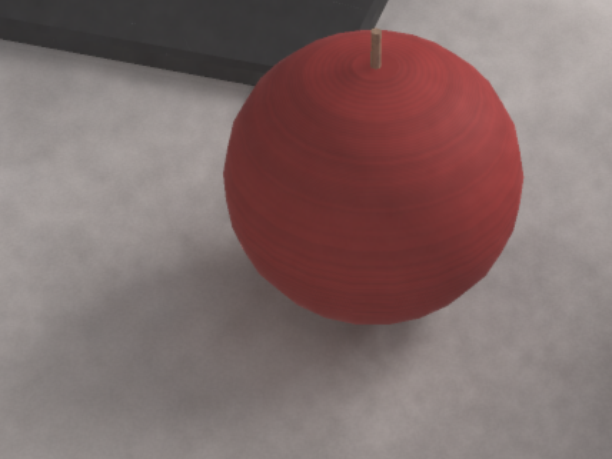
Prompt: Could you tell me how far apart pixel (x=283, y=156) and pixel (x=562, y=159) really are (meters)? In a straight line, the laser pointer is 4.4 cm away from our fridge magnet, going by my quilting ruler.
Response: Approximately 0.123 meters

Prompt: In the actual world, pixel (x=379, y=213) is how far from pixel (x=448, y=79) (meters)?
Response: Approximately 0.039 meters

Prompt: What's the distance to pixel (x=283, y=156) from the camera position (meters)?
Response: Approximately 0.252 meters

